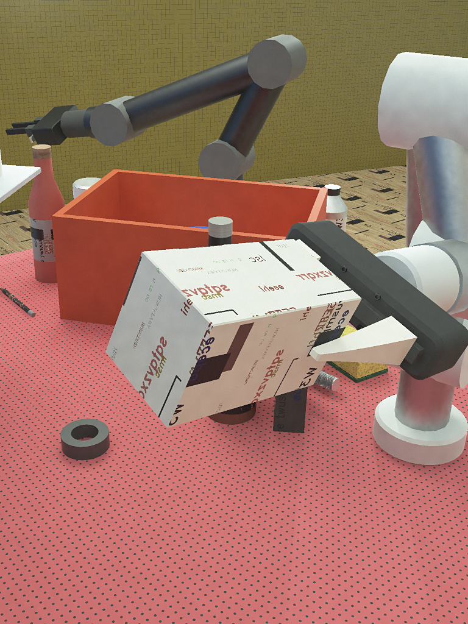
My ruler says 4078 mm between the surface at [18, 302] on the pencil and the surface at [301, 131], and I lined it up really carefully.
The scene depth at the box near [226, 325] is 476 mm.
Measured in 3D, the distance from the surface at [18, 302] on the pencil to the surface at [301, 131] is 4078 mm.
